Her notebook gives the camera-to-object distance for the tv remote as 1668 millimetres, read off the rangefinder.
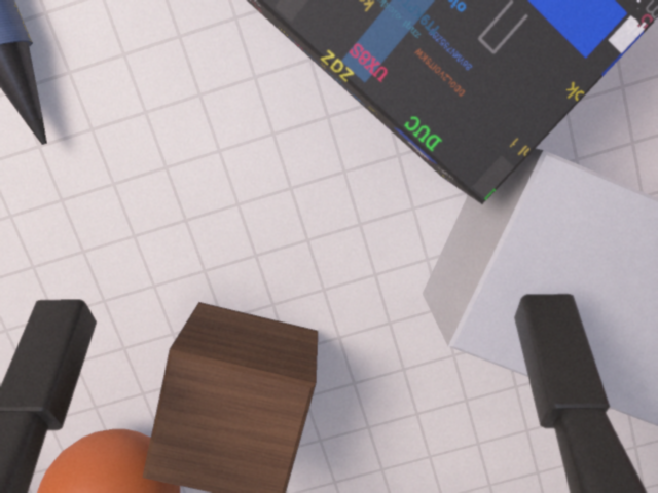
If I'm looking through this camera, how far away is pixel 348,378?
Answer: 185 millimetres
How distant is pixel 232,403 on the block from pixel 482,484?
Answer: 97 millimetres
